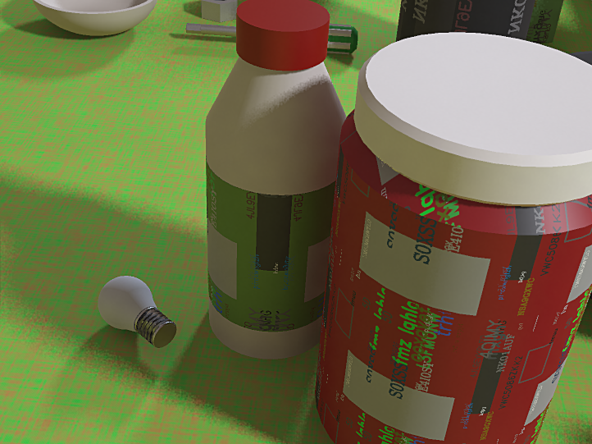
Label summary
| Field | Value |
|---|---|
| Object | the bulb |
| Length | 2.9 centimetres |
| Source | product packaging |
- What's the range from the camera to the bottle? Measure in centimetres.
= 22.9
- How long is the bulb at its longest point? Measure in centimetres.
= 2.9
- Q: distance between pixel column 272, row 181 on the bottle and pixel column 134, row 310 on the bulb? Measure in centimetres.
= 7.3
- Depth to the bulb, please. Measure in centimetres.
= 26.6
